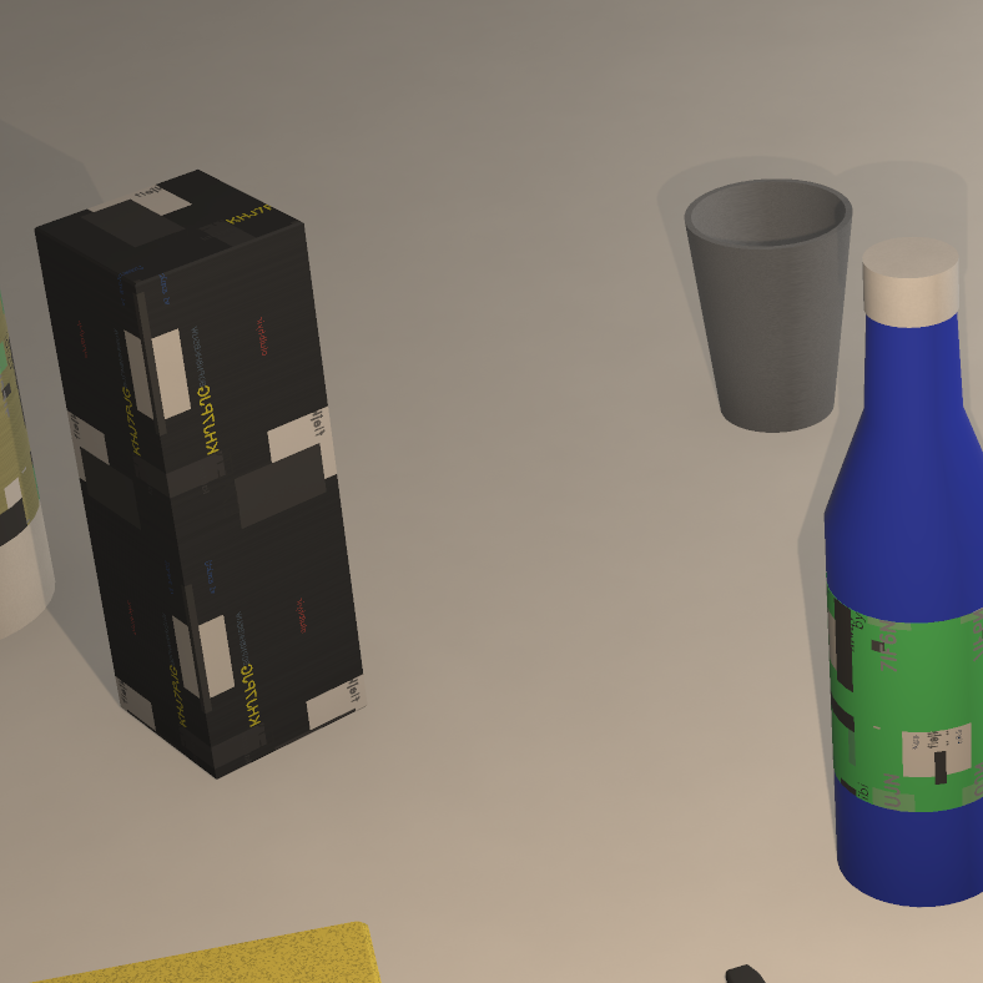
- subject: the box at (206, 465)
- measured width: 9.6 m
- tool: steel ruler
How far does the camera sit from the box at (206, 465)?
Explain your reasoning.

9.6 m can't be right, so I'll go by the picture.
Physical size ≈ 9.6 cm
Endpoints: (82, 497), (334, 451)
Size in pixels = √((334 − 82)² + (497 − 451)²) = 256 px
Focal length ≈ 2970 px
Distance = focal length × physical size ÷ size in pixels = 2970 × 9.6 ÷ 256 = 111.4 cm
